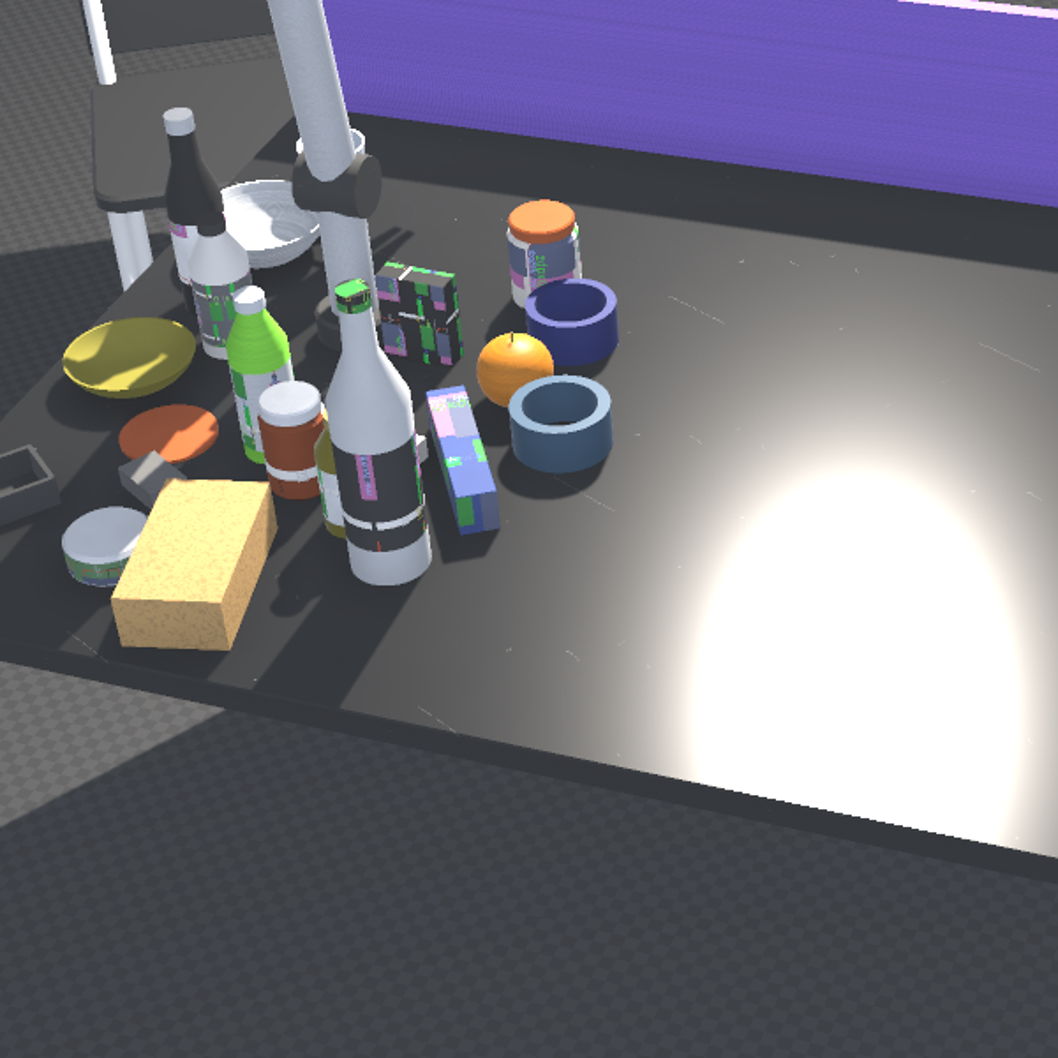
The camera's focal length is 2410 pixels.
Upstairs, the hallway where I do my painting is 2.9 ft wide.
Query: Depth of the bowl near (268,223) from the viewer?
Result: ~9 ft
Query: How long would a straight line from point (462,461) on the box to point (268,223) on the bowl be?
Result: ~1.9 ft
